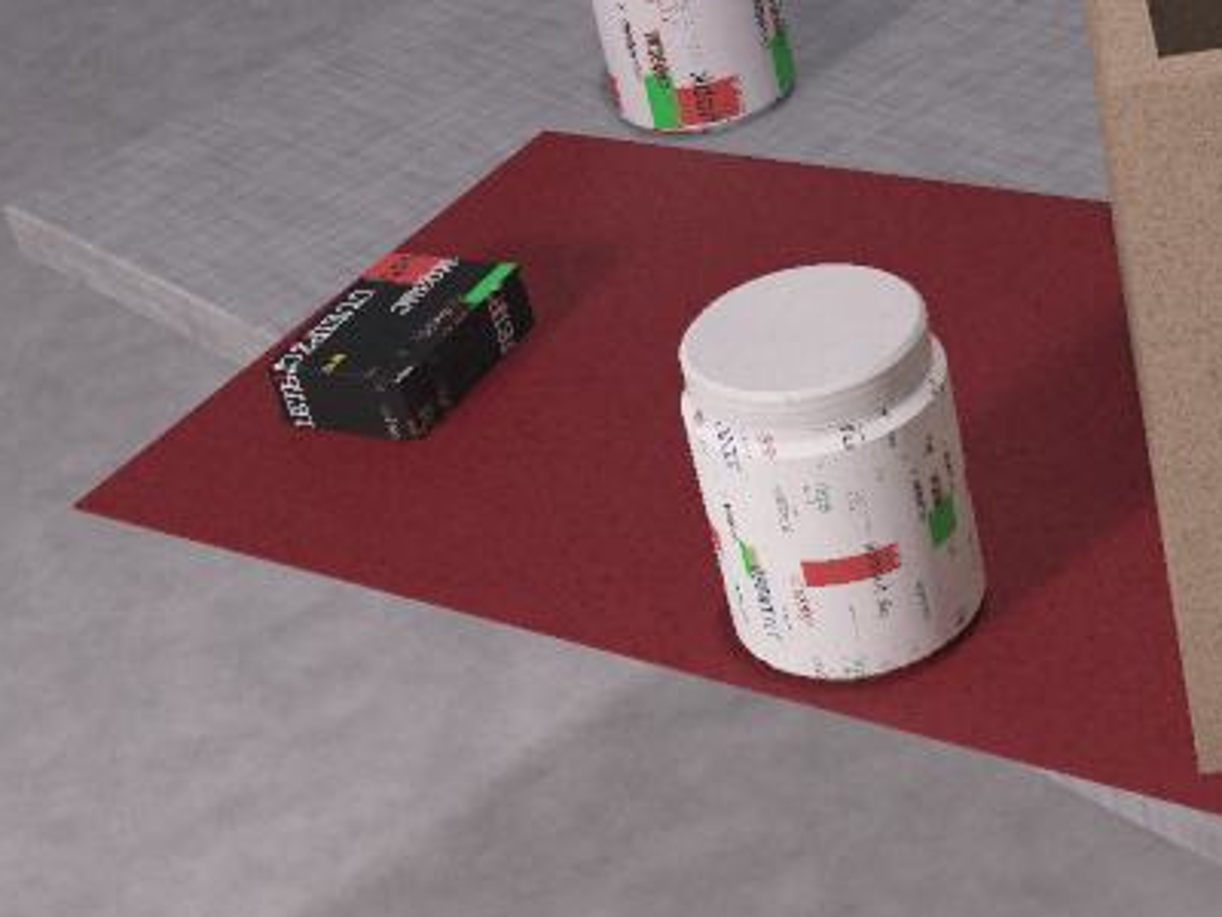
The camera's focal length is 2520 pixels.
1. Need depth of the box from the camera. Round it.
38 inches
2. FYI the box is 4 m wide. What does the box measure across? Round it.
It looks closer to 4 inches, so I'd double-check that 4 m.
